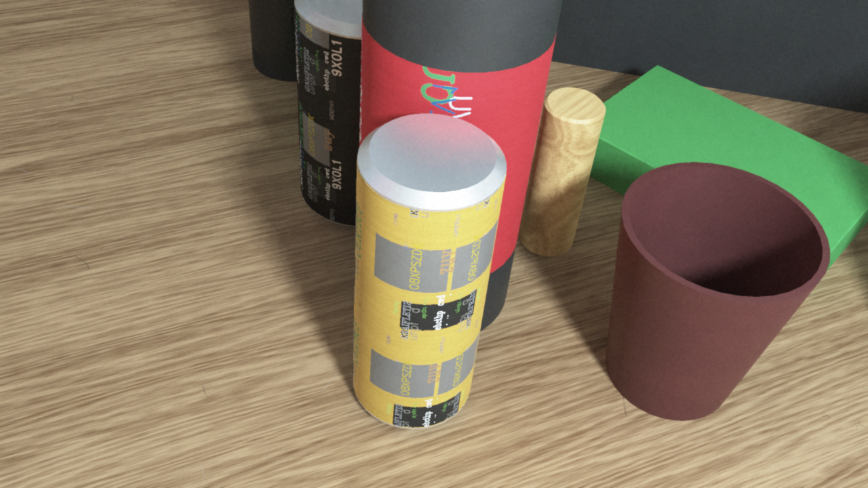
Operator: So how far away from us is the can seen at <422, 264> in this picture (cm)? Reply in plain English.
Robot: Maybe 31.6 cm.
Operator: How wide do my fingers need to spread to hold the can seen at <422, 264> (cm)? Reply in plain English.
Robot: I'd say 5.1 cm.
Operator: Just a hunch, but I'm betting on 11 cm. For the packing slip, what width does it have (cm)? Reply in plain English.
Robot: Around 5.1 cm across.
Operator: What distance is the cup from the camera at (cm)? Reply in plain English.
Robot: The cup sits about 41 cm away.
